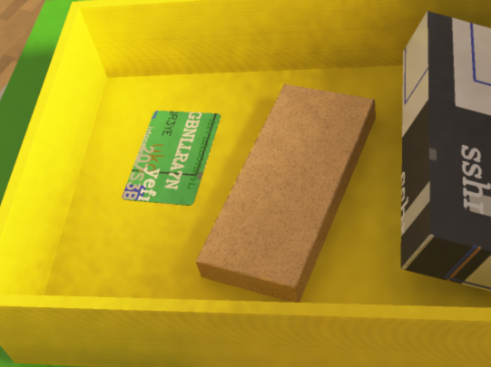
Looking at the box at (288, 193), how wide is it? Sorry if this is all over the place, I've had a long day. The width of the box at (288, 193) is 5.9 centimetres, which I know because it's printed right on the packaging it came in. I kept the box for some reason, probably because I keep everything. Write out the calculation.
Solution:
Actual size = 5.9 cm (given)
Answer: 5.9 cm
